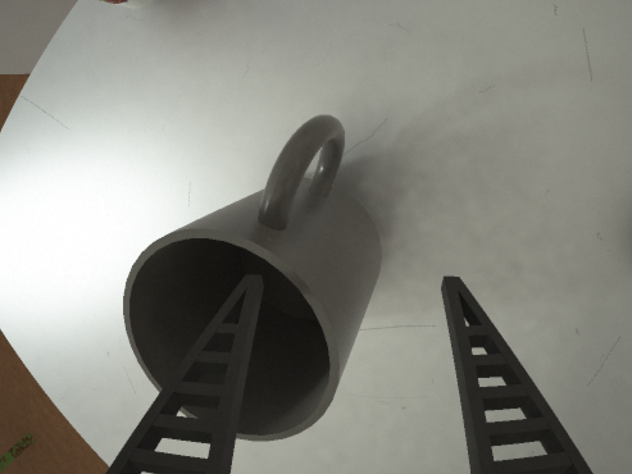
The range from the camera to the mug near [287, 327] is 8.8 inches.
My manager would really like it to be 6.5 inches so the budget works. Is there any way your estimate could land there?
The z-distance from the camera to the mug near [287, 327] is 8.8 inches.
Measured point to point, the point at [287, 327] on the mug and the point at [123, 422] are 8.6 inches apart.
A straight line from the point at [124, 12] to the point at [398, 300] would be 9.4 inches long.
